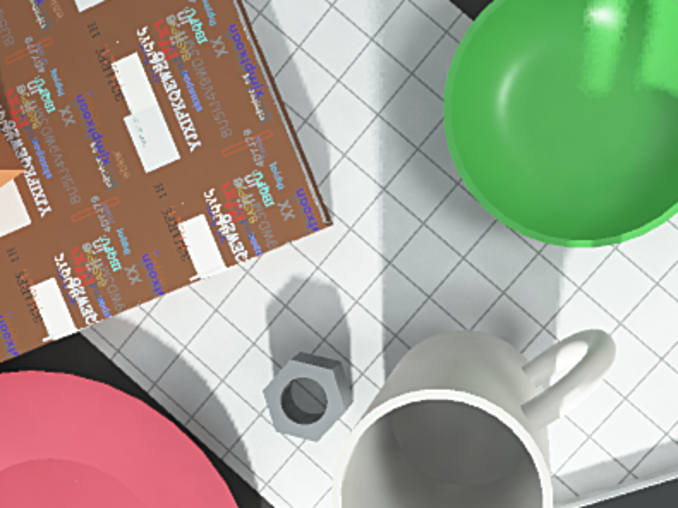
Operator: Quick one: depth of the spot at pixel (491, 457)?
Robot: 378 millimeters.
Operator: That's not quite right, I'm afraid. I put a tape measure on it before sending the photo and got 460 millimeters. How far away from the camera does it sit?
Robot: 460 millimeters.
